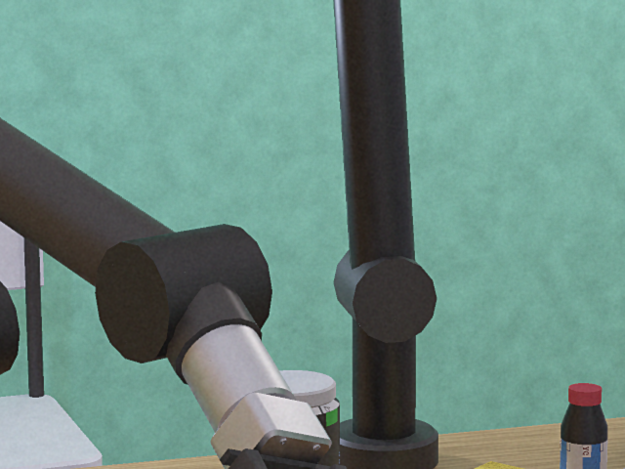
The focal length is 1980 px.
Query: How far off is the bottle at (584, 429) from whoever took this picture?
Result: Maybe 179 centimetres.
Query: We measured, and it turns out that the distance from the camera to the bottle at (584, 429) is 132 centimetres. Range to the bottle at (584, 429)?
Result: Depth: 132 centimetres.
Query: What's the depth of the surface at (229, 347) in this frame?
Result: It's 109 centimetres away.
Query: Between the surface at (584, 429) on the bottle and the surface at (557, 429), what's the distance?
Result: It comes to 21 centimetres.
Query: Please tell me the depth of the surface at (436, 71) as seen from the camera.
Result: The depth is 316 centimetres.
